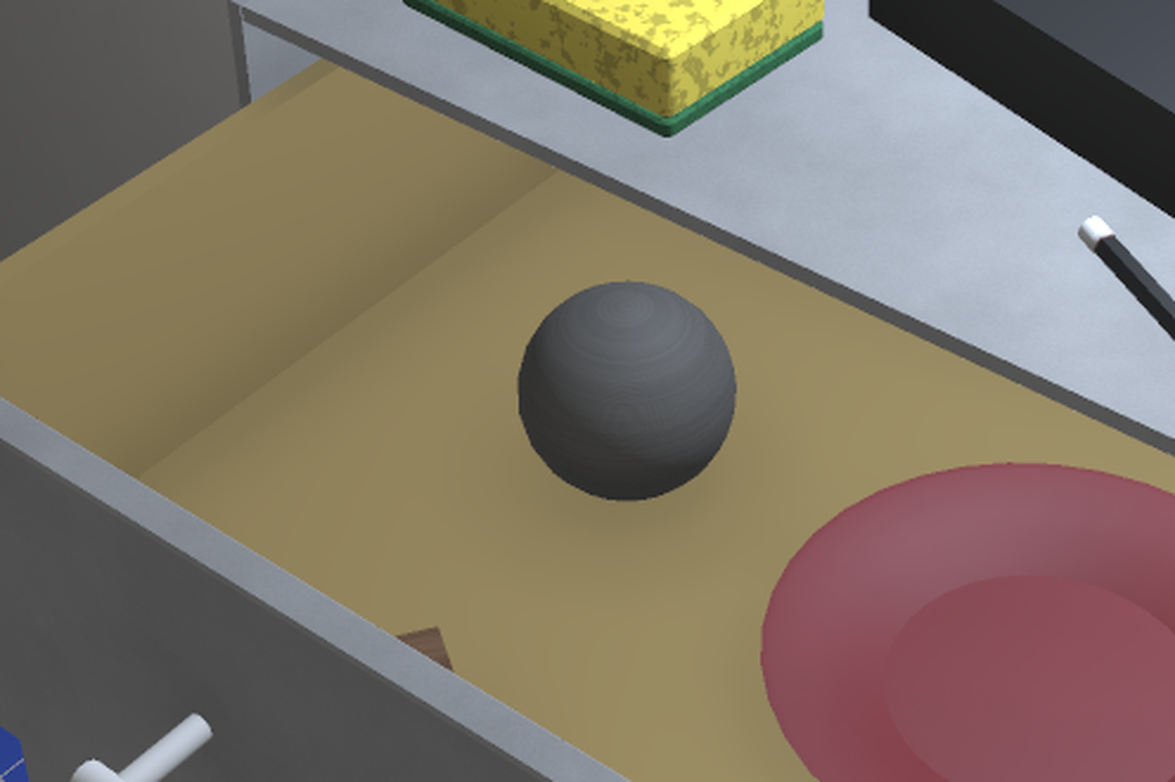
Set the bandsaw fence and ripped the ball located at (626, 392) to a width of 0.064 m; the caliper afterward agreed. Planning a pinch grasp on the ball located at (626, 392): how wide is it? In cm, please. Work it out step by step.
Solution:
Actual size = 6.4 cm, as given
There's nothing to calculate: the width is 6.4 cm.
